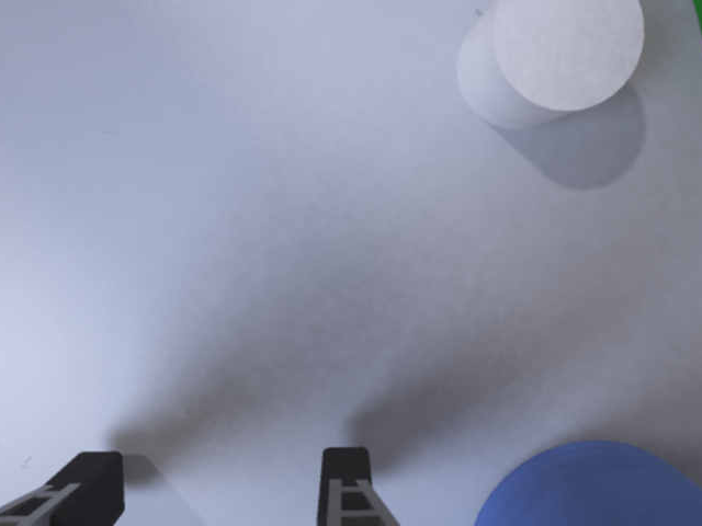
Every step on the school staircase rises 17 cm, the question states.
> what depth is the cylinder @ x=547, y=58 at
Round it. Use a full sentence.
The cylinder @ x=547, y=58 sits 12 cm from the camera.
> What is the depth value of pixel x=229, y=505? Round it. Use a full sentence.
Pixel x=229, y=505 has a depth from the camera of 16 cm.
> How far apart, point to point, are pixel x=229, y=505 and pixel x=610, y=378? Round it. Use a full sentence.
A string stretched from pixel x=229, y=505 to pixel x=610, y=378 would measure 10 cm.
